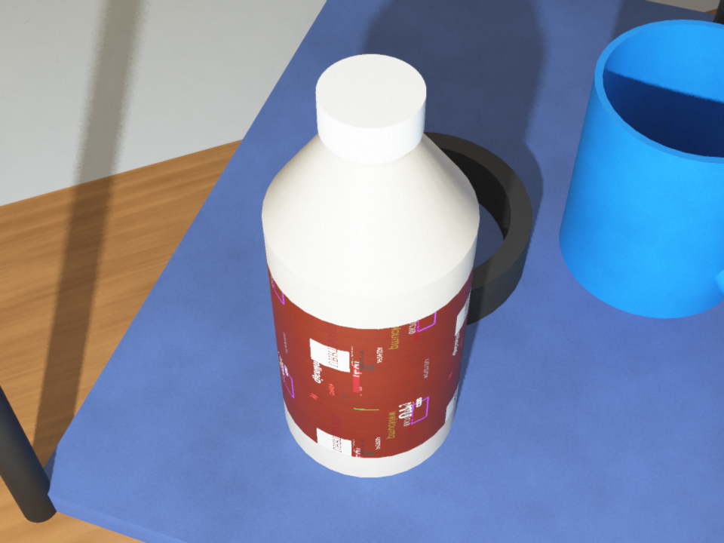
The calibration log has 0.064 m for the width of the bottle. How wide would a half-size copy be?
0.032 m

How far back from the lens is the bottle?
about 0.296 m

